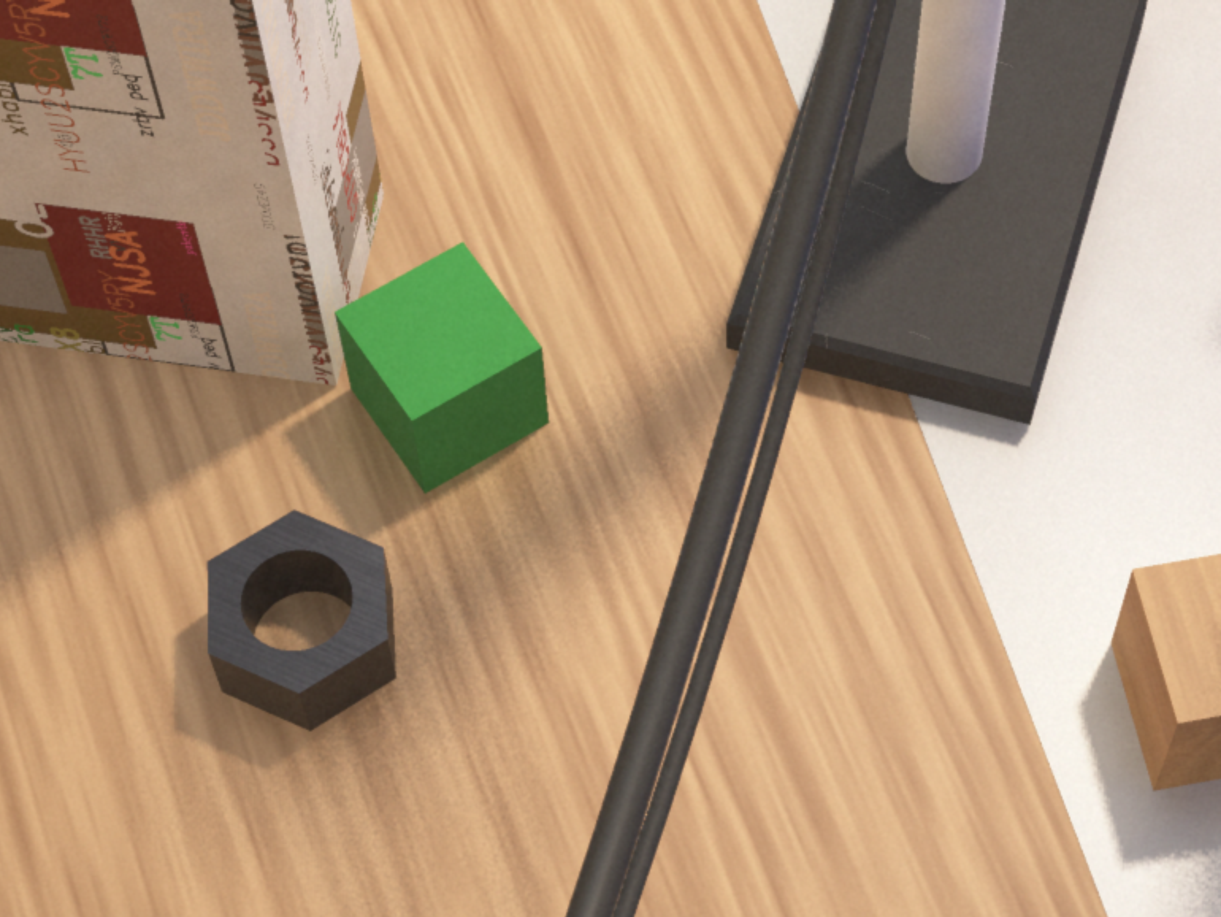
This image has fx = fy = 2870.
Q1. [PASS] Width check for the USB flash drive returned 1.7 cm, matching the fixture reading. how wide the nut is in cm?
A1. roughly 4 cm

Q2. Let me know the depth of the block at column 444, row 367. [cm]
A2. roughly 63.1 cm

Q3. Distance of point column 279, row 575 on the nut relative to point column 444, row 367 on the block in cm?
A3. roughly 5.9 cm

